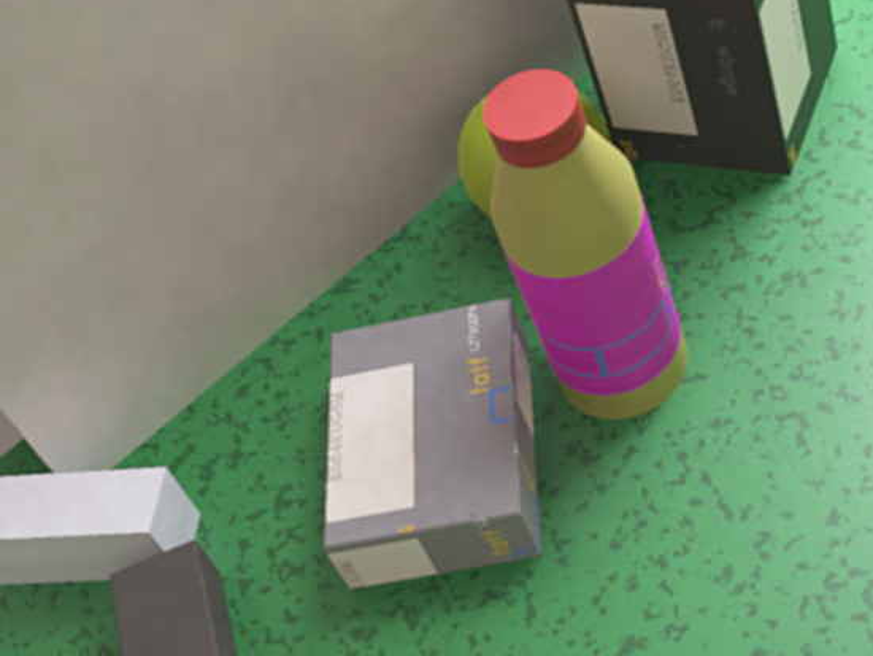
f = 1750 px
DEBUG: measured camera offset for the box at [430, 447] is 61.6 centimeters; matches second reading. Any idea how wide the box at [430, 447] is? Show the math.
Depth = 61.6 cm (from the question)
Endpoints: (328, 449), (532, 437)
Apparent size = sqrt((532 - 328)^2 + (449 - 437)^2) = 204 px
Physical size = depth * apparent size / focal length = 61.6 * 204 / 1750 = 7.2 cm
